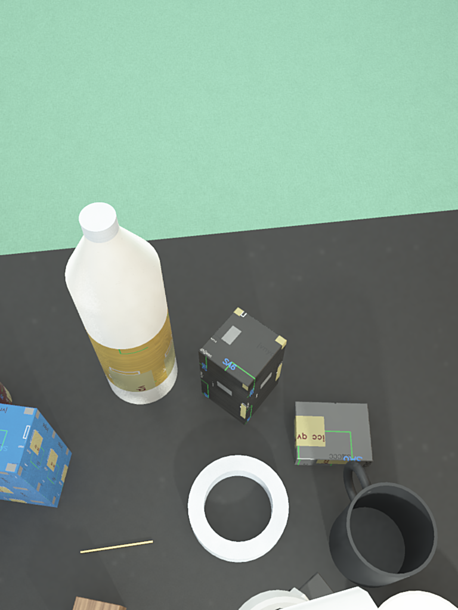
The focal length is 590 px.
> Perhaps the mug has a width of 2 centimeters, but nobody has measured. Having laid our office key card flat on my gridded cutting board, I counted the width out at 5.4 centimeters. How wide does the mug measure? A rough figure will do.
about 10 centimeters
